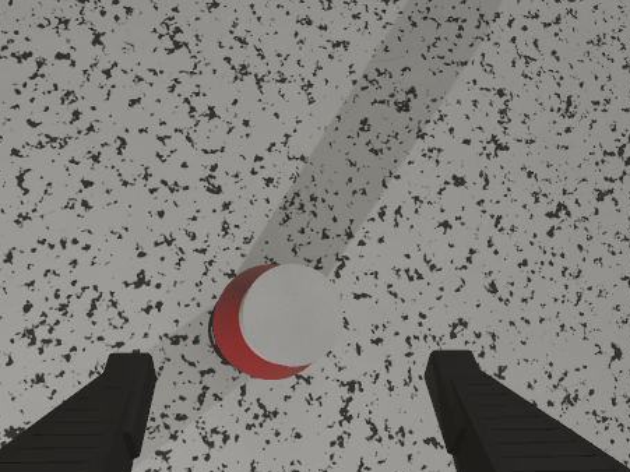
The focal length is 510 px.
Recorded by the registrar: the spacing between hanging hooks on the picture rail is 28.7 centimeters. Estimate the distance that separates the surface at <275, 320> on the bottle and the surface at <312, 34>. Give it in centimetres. 23.4 cm.
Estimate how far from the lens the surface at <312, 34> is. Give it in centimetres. 32.4 cm.
